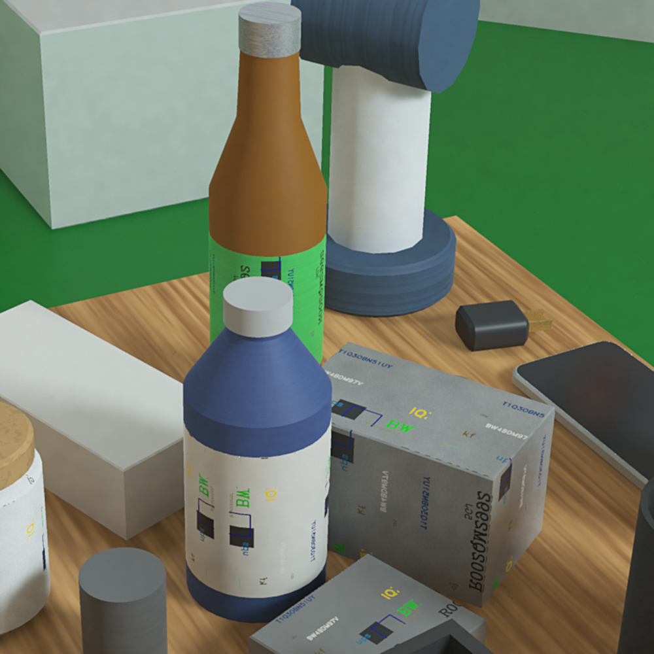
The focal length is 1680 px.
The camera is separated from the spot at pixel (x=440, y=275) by 1.019 meters.
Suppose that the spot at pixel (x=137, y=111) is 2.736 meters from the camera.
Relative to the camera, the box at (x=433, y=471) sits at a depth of 0.764 meters.
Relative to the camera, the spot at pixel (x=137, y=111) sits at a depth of 2.736 meters.
